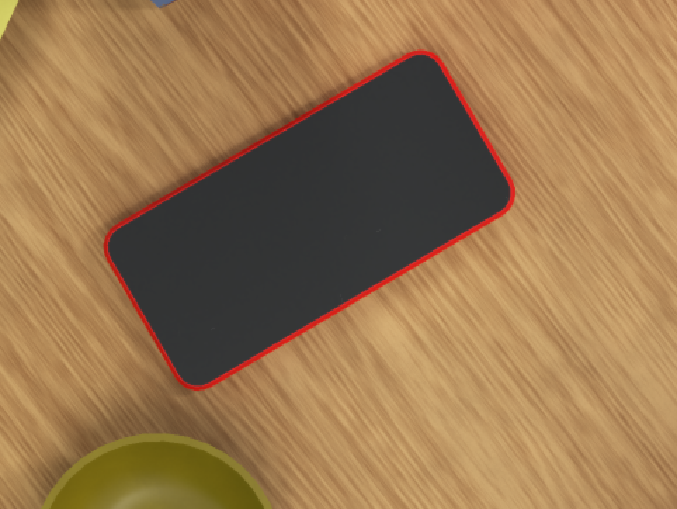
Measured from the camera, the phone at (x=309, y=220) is 1.014 meters away.
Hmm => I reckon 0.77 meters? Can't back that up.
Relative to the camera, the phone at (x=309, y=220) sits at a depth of 1.014 meters.
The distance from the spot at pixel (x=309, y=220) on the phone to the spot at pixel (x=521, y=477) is 0.135 meters.
